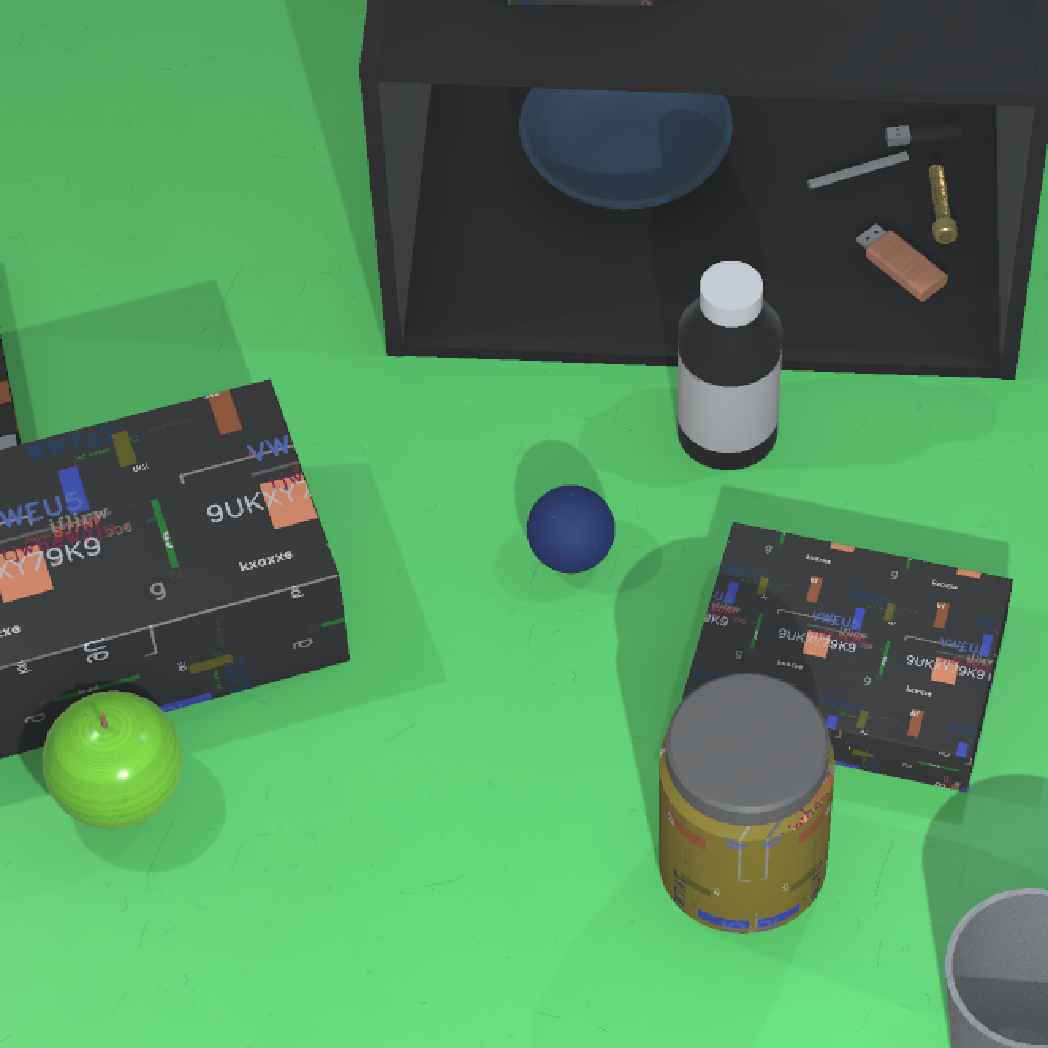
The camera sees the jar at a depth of 1.53 meters.
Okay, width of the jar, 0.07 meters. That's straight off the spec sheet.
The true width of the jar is 0.07 meters.
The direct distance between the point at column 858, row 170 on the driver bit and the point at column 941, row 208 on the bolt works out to 0.05 meters.
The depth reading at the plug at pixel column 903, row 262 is 1.7 meters.
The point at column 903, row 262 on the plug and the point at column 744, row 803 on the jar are 0.37 meters apart.
